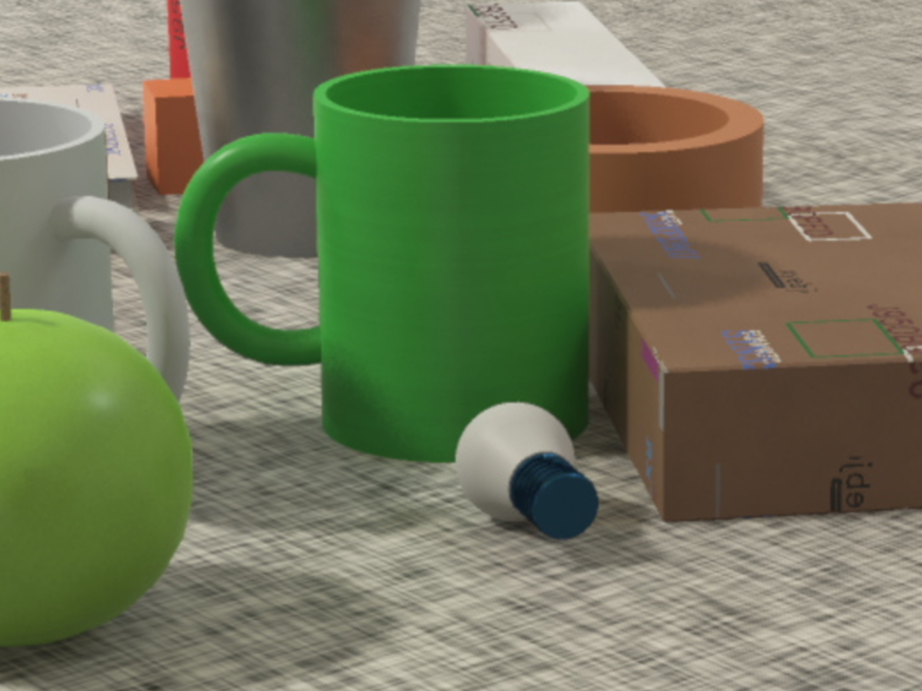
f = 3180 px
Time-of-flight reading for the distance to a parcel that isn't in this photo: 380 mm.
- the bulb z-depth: 749 mm
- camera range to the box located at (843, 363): 771 mm
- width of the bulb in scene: 28 mm
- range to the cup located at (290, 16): 972 mm
